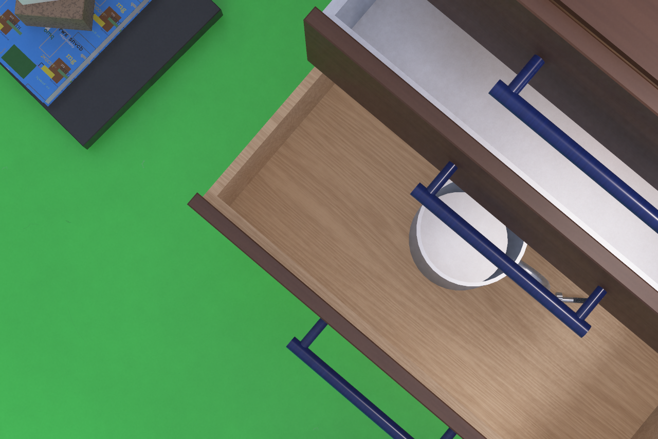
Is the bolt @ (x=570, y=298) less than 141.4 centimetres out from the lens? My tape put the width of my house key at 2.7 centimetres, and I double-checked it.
yes

